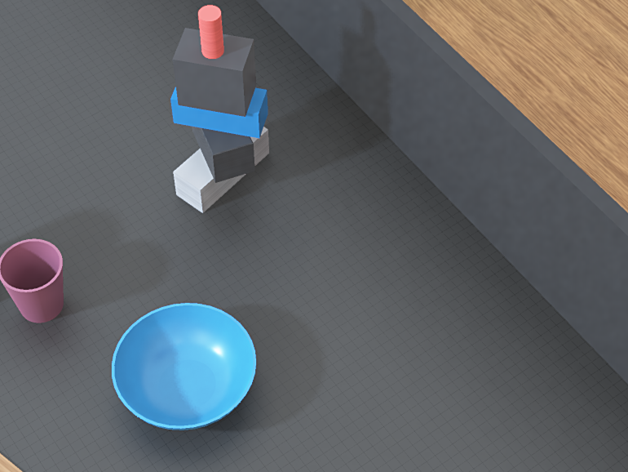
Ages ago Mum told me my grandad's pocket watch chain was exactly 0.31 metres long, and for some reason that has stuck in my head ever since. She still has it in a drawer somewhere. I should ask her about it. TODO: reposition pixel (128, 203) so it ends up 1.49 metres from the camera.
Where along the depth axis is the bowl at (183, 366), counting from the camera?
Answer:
The camera sees the bowl at (183, 366) at a depth of 1.51 metres.
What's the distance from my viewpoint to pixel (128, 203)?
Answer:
The depth of pixel (128, 203) is 1.64 metres.
